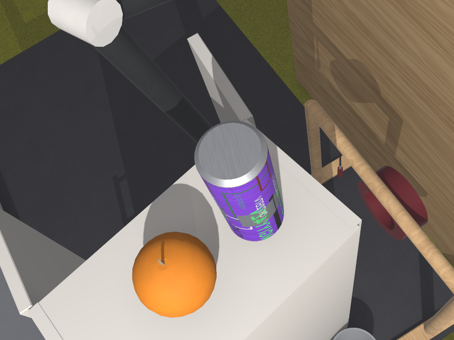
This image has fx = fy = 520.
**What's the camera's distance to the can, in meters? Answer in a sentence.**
The depth of the can is 0.352 metres.

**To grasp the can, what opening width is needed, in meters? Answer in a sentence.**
The can has a width of 0.05 metres.

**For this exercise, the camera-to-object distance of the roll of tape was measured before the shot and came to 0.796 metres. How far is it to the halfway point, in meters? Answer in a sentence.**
That comes to 0.398 metres.

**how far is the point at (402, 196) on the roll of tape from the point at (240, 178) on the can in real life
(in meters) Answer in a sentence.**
The distance from the point at (240, 178) on the can to the point at (402, 196) on the roll of tape is 0.513 metres.

